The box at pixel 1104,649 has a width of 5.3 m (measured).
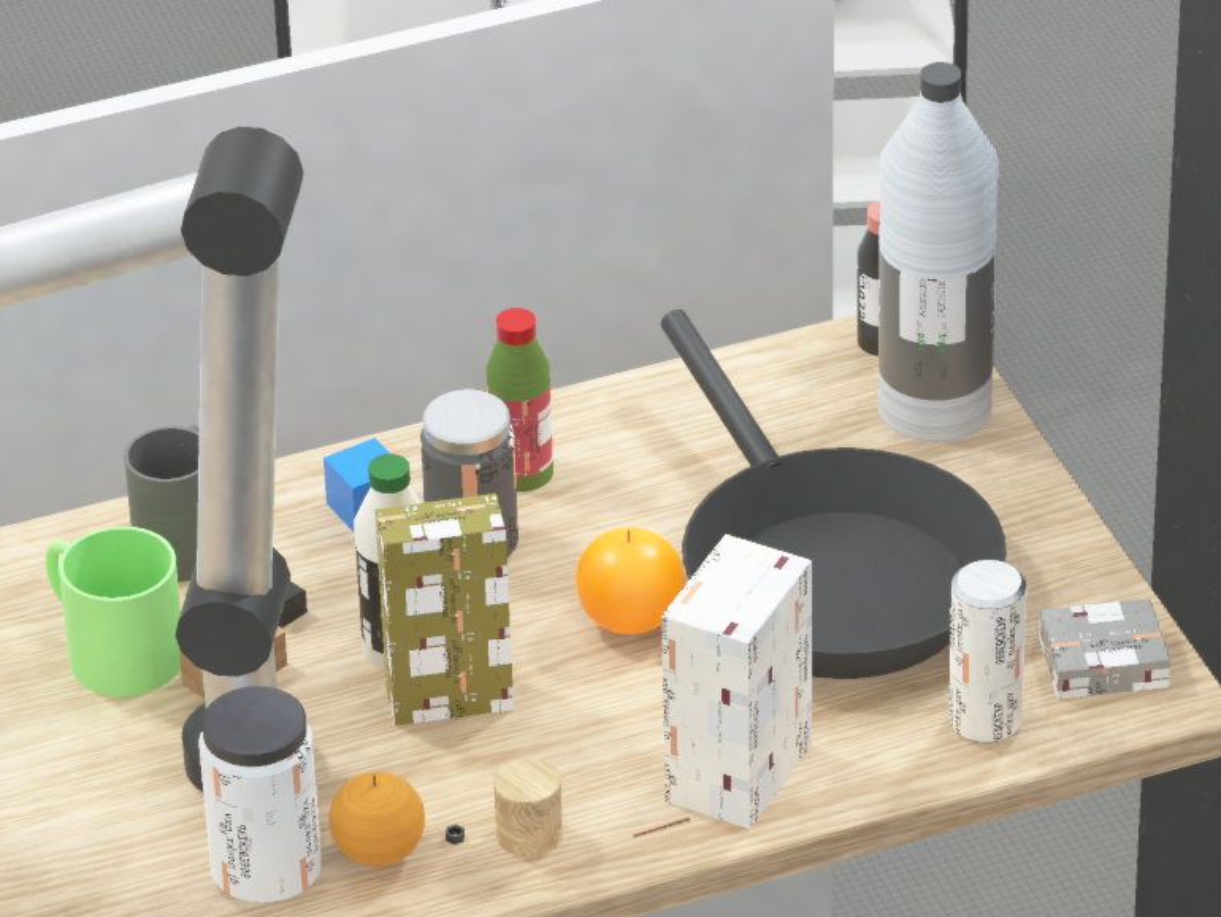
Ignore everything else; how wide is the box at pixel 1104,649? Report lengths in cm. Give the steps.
5.3 m can't be right, so I'll go by the picture.
Distance from the camera ≈ 417.8 cm
Opposite edges: (1045, 655), (1162, 642)
Apparent span = √((1162 − 1045)² + (655 − 642)²) = 118 px
Focal length ≈ 5750 px
Actual span = distance from the camera × apparent span / focal length = 417.8 × 118 / 5750 = 8.6 cm
